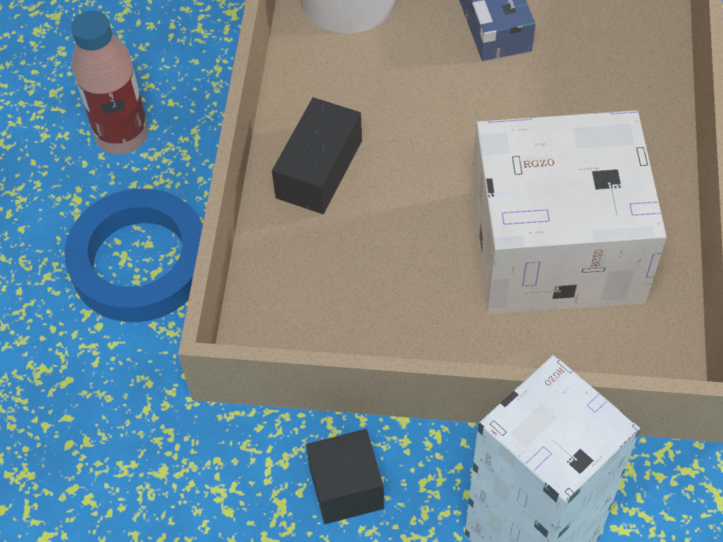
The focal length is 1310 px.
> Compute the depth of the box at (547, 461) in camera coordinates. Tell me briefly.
Roughly 30 inches.
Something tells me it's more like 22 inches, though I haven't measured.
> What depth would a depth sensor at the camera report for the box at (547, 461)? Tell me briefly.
Close to 30 inches.
